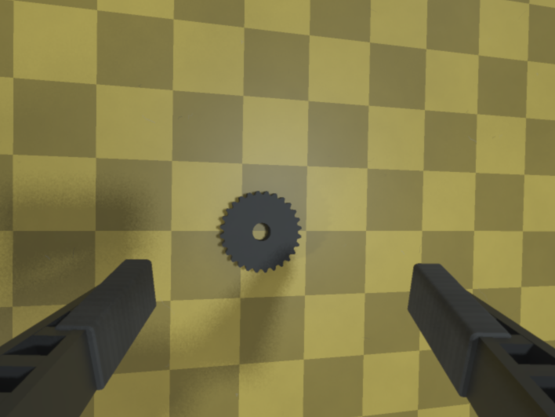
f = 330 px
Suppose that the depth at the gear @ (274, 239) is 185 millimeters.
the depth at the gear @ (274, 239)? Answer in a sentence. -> The gear @ (274, 239) is at a depth of 185 millimeters.
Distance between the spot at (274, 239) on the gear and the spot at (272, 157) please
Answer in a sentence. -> Between the spot at (274, 239) on the gear and the spot at (272, 157), the distance is 47 millimeters.
